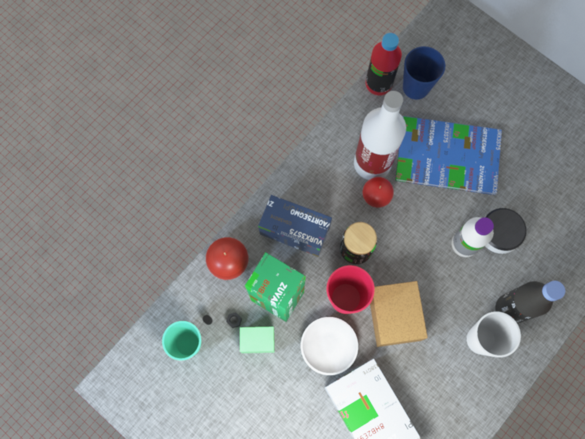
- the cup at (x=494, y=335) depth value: 1289 mm
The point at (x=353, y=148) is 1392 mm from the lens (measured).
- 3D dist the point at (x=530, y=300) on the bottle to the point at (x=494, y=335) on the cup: 166 mm
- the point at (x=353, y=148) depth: 1392 mm
